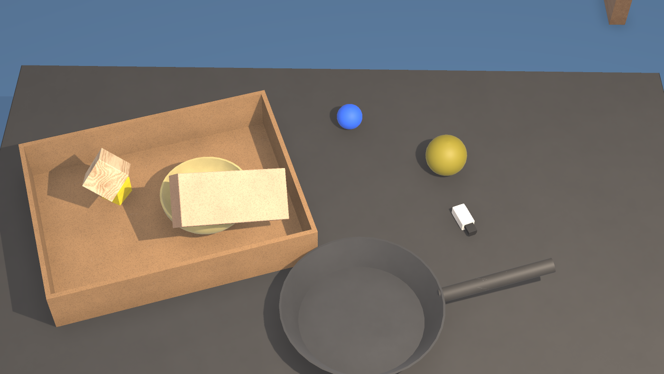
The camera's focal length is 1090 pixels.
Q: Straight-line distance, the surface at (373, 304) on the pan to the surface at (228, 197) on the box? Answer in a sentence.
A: It's about 0.27 metres.
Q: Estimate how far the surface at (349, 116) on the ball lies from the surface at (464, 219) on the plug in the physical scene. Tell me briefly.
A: Estimated: 0.26 metres.
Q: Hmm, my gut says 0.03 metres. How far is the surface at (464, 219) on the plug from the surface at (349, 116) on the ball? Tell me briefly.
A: Straight line: 0.26 metres.
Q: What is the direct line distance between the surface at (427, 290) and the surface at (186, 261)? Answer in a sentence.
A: It comes to 0.36 metres.
